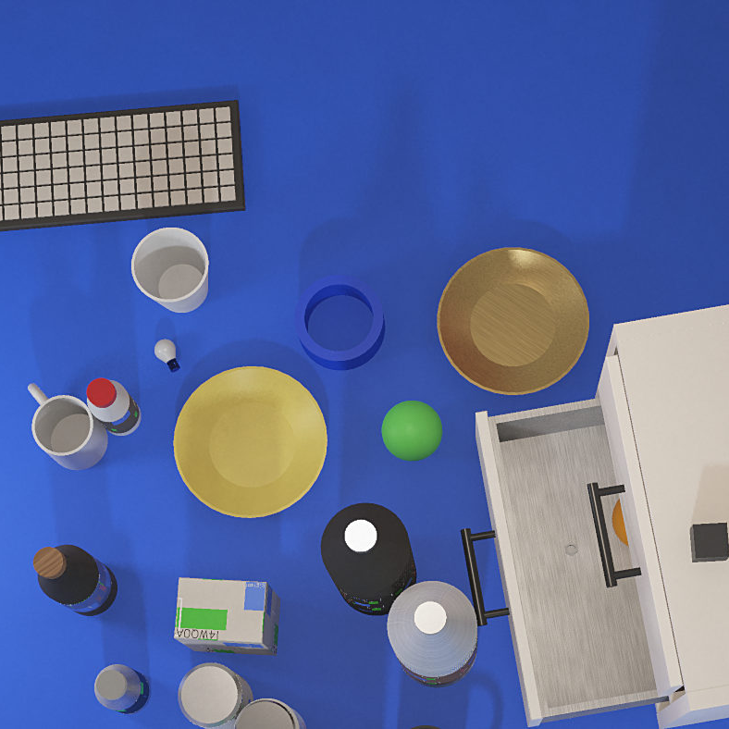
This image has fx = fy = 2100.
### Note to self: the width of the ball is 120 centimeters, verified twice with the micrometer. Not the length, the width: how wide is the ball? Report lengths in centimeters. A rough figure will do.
I think there's been a mix-up: it looks like 6 centimeters, not 120 centimeters.

